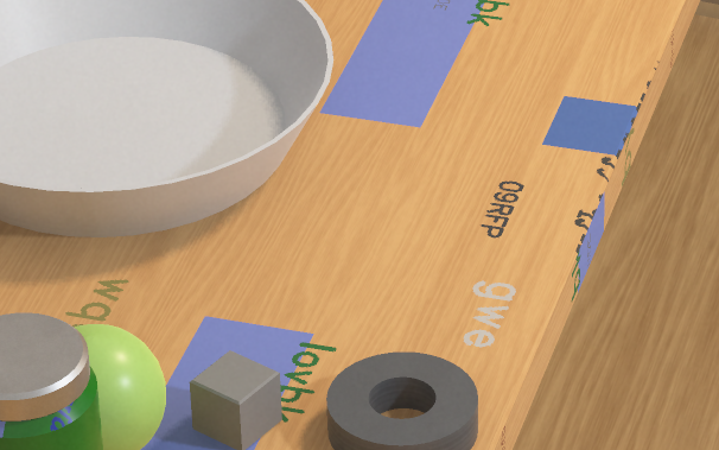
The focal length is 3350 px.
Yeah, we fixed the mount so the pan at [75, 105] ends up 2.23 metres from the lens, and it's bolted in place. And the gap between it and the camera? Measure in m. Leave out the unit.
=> 2.23
